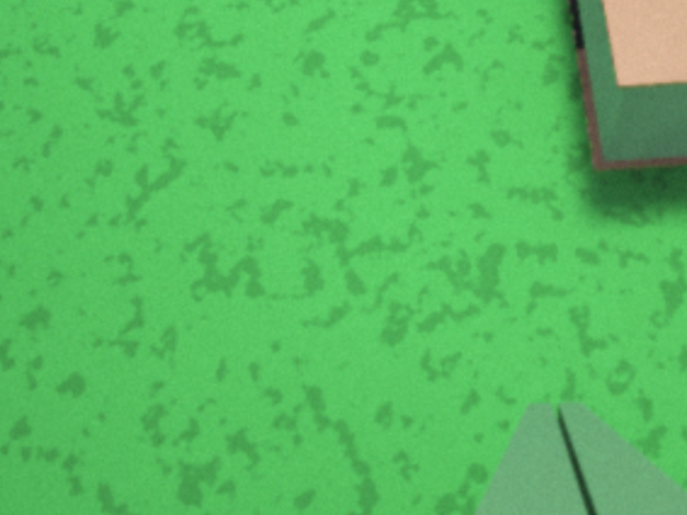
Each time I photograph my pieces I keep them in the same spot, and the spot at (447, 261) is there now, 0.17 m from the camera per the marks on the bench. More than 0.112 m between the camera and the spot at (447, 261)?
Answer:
Yes
